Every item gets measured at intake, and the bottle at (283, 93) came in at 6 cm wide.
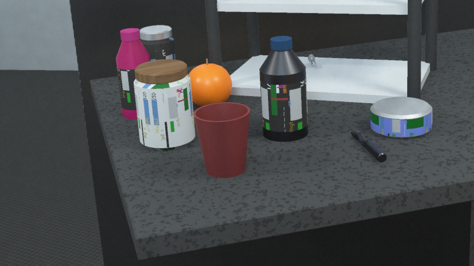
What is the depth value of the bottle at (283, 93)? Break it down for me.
Actual span: about 6.0 cm, as given
Opposite edges: (260, 89), (306, 87)
Span in the image = sqrt((306 - 260)^2 + (89 - 87)^2) = 46 px
Focal length: about 800 px
Distance from the camera = focal length * actual span / span in the image = 800 * 6.0 / 46 = 104.3 cm
